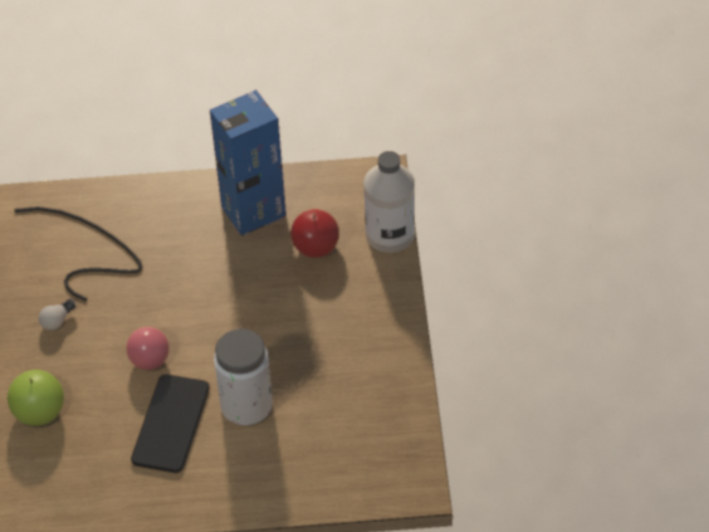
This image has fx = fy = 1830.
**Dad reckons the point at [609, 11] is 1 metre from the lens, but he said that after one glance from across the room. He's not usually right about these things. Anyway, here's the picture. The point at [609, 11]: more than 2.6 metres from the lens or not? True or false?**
True.

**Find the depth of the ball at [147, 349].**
It's roughly 2.4 metres from the lens.

